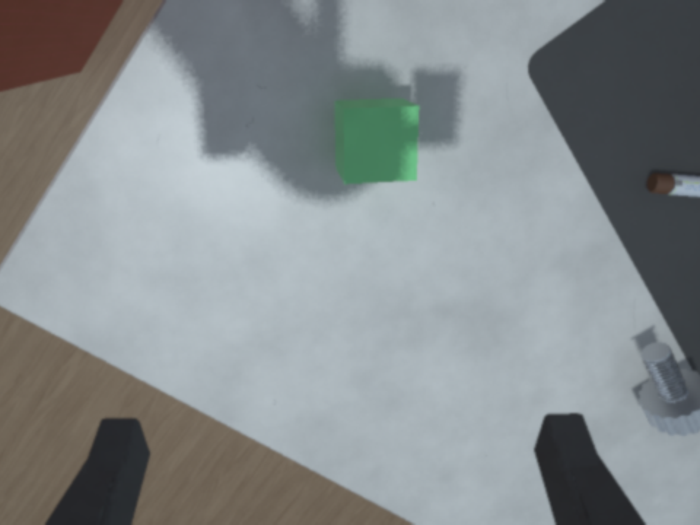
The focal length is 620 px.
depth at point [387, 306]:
0.416 meters.
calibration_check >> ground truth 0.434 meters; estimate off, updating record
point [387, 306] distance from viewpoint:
0.434 meters.
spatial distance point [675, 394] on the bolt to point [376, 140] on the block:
0.293 meters.
